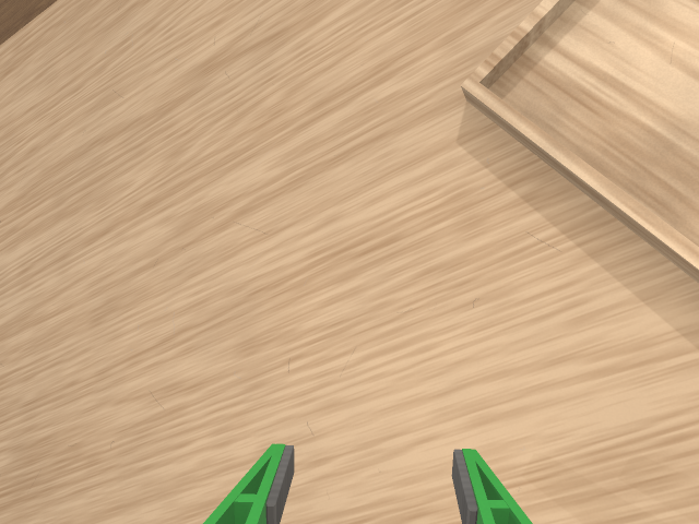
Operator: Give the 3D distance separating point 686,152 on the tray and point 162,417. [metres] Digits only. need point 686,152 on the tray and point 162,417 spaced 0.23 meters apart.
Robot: 0.271
